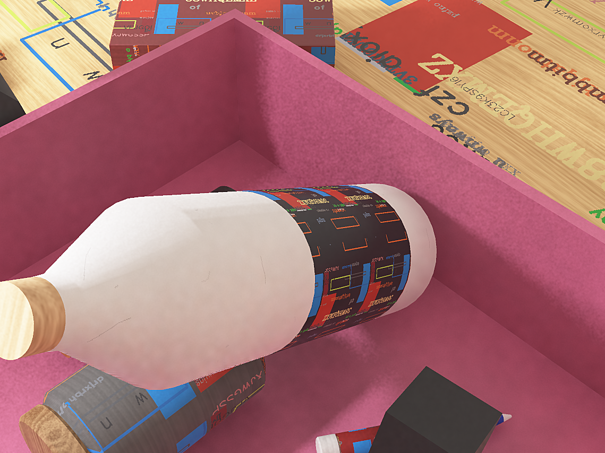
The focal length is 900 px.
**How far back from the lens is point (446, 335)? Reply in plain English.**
The distance from the camera to point (446, 335) is 60.3 cm.

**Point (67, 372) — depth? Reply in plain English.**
Point (67, 372) sits 57.7 cm from the camera.

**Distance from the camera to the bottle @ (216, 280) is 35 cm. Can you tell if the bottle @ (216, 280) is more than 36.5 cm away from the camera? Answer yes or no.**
no

